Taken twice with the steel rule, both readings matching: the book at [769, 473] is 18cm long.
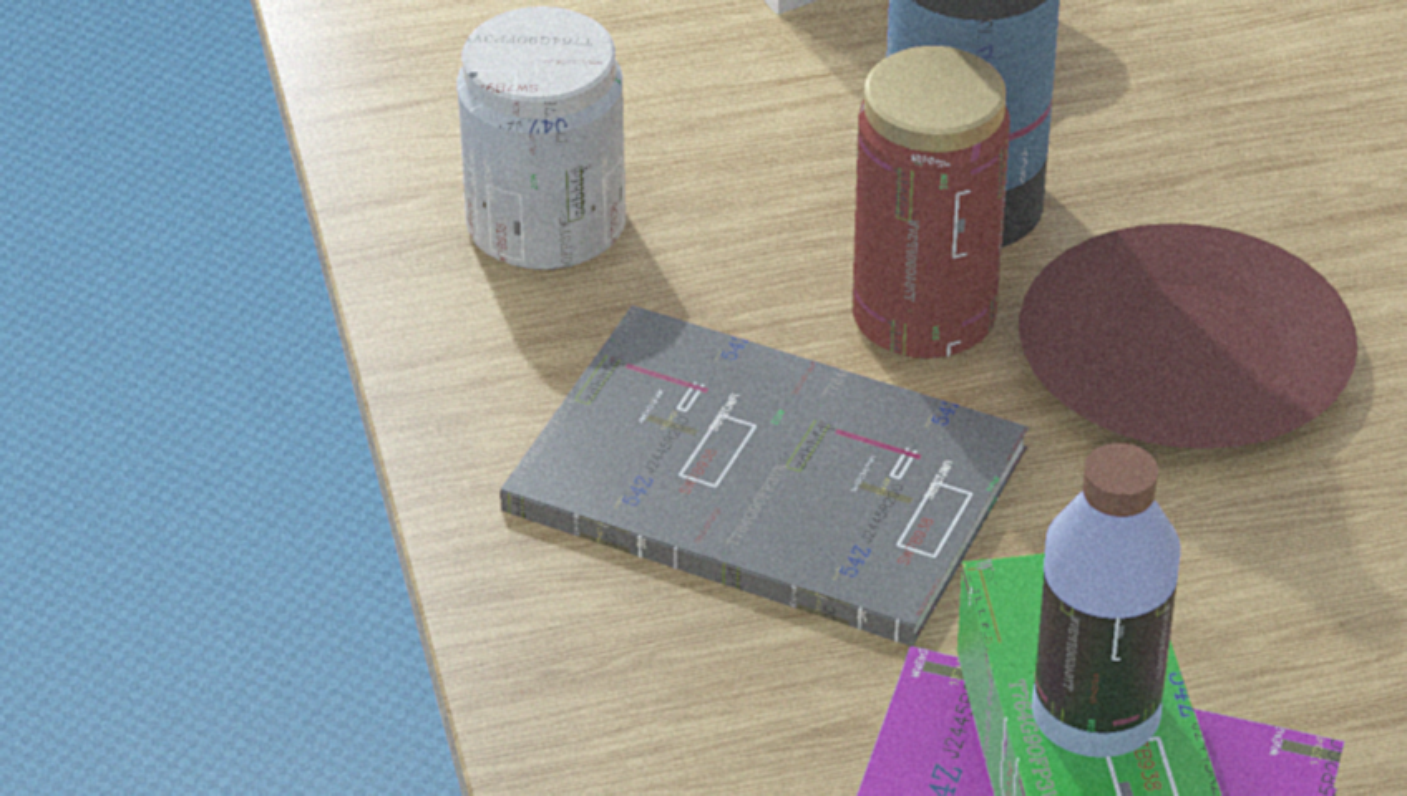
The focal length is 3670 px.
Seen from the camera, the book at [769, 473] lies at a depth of 146cm.
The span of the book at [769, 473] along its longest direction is 18cm.
